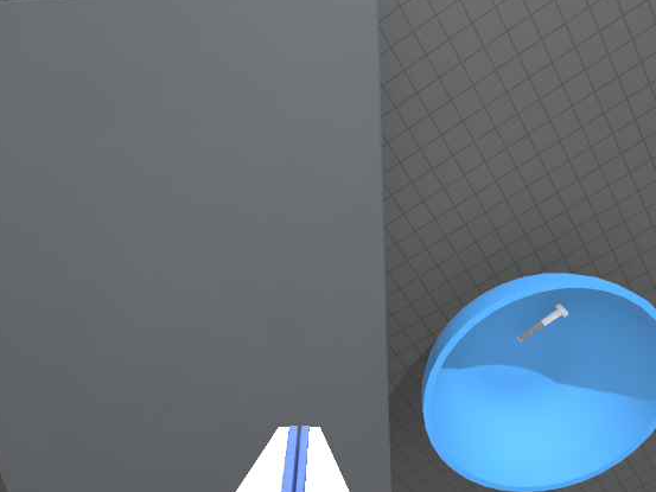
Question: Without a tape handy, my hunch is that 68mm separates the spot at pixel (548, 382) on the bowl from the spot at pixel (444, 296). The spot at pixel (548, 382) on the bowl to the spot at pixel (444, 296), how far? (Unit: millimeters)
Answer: 69mm

